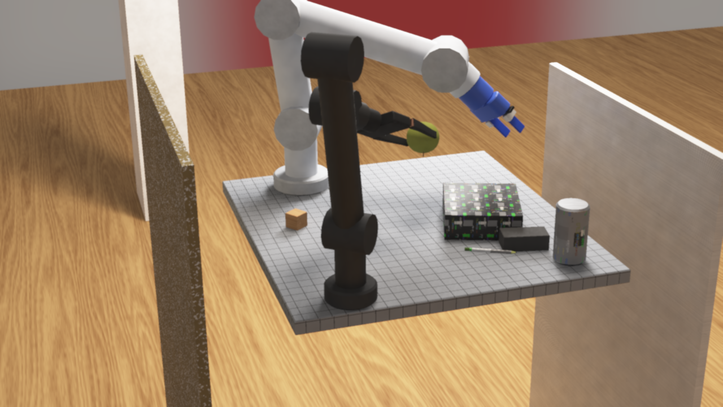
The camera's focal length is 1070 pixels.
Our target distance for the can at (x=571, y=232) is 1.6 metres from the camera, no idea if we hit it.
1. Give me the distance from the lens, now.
Approximately 2.1 metres.
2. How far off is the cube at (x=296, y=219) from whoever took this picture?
Approximately 2.29 metres.
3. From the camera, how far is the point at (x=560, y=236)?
Approximately 2.11 metres.
